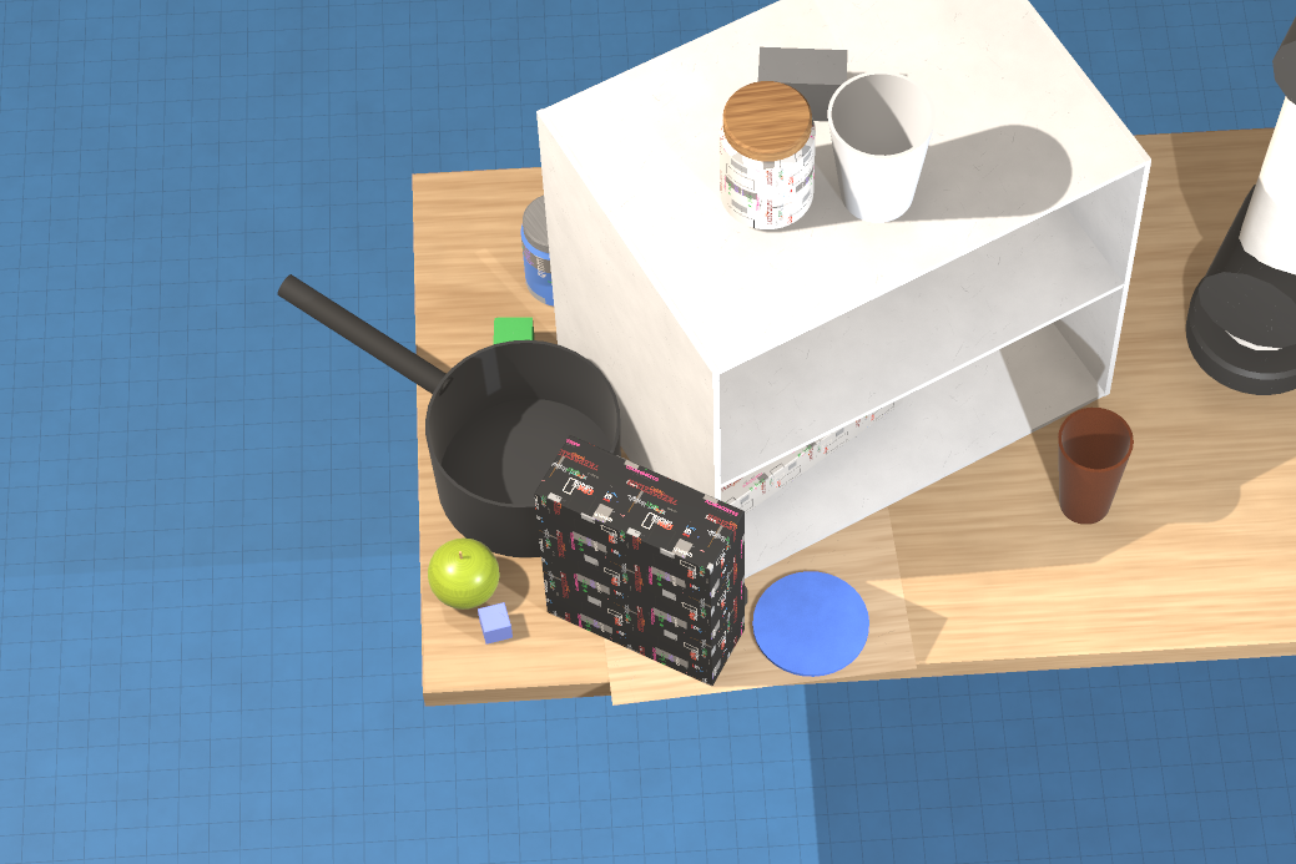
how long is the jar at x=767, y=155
Around 0.4ft
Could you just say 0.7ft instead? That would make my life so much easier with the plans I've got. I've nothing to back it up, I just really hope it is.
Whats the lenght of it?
Around 0.4ft
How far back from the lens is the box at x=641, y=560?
Around 9.1ft
